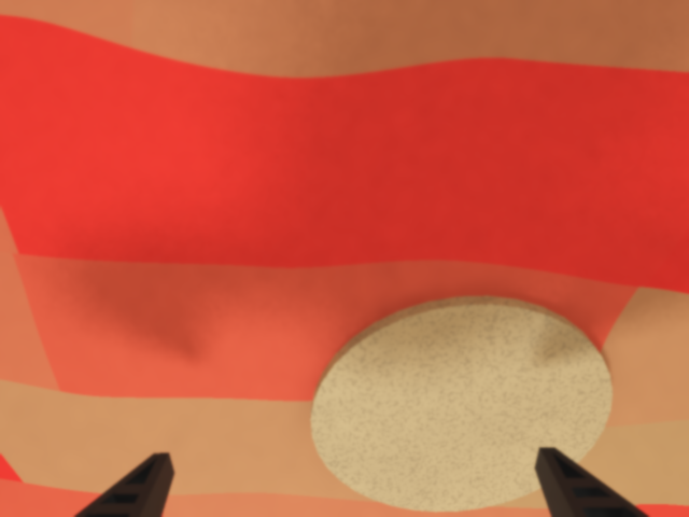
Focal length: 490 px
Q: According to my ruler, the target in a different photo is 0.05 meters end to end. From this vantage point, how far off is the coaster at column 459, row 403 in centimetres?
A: ~15.1 centimetres.
